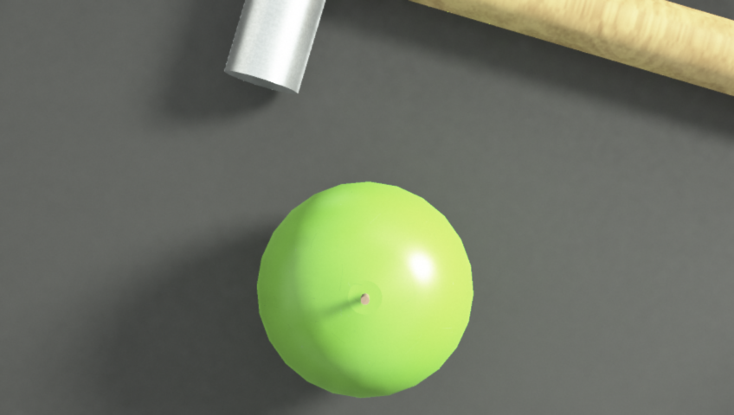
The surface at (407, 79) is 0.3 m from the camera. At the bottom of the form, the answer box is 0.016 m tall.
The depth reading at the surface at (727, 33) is 0.279 m.
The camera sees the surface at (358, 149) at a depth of 0.3 m.
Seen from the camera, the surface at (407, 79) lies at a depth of 0.3 m.
